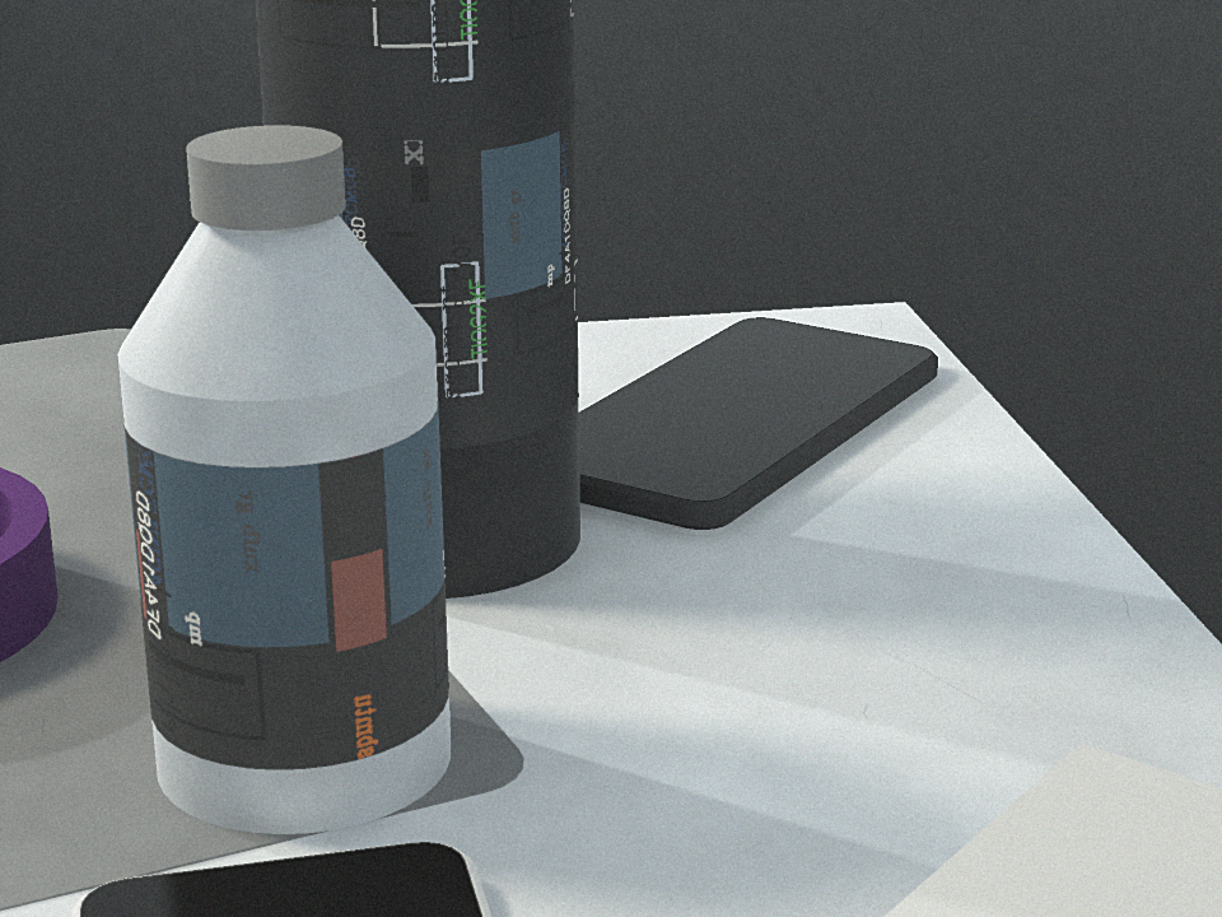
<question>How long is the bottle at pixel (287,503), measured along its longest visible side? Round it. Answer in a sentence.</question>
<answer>I make the bottle at pixel (287,503) about 14 centimetres.</answer>
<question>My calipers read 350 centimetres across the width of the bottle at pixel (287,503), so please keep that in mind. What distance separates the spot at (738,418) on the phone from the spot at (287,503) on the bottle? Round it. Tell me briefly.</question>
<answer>Just about 24 centimetres.</answer>
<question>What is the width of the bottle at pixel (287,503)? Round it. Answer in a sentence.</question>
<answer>350 centimetres can't be right. It looks like about 6 centimetres.</answer>
